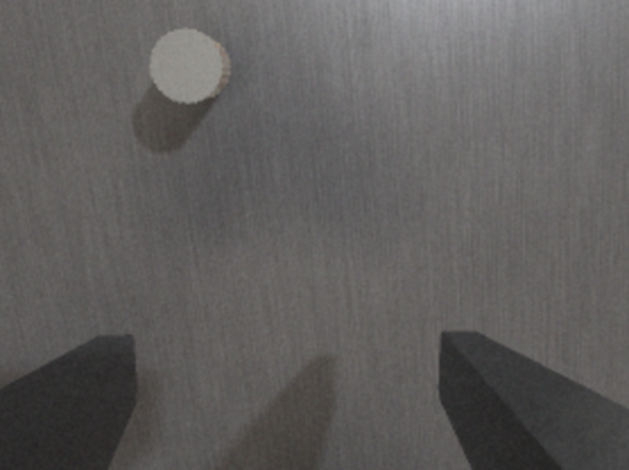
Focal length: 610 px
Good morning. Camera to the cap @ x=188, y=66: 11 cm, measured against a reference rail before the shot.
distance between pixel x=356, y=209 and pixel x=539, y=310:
5.3 cm.
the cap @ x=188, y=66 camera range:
11 cm.
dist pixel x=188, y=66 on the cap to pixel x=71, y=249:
5.8 cm.
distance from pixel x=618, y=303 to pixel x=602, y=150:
3.9 cm.
